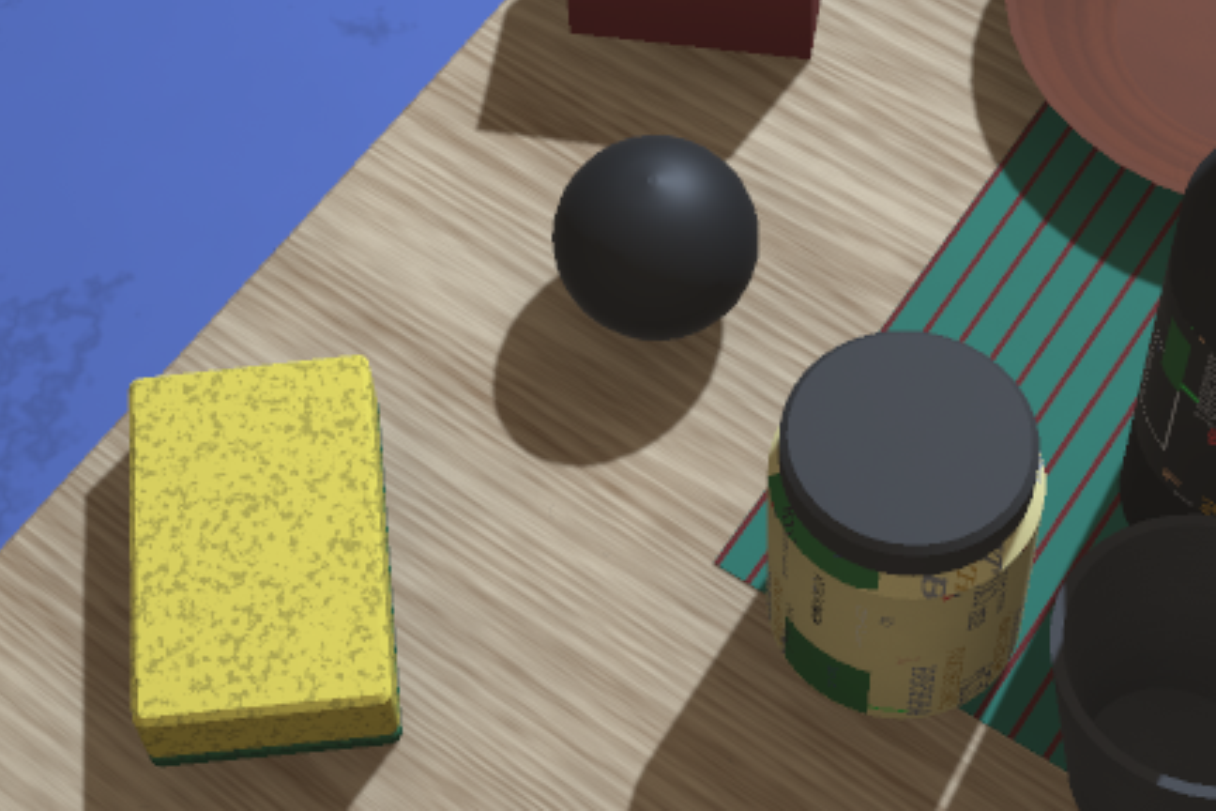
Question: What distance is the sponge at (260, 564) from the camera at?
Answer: approx. 760mm

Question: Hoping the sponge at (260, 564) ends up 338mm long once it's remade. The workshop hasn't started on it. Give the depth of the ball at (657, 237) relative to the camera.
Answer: approx. 775mm

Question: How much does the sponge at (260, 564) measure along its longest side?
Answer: approx. 112mm

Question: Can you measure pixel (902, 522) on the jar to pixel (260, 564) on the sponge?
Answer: approx. 185mm

